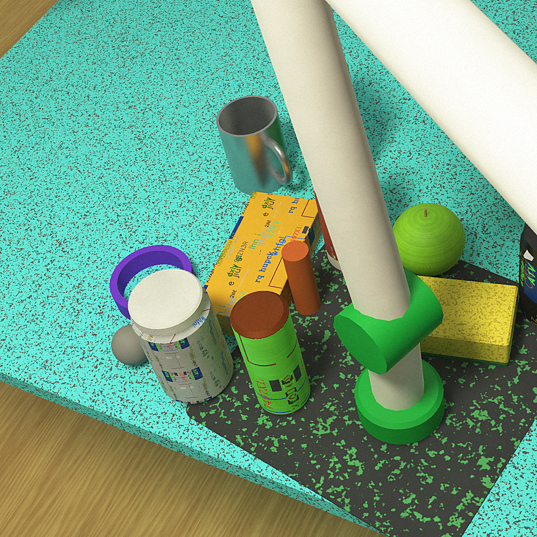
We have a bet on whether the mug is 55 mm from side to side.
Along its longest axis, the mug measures 116 mm.
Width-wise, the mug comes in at 69 mm.
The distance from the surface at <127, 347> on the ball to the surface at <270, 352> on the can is 194 mm.
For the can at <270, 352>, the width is 51 mm.
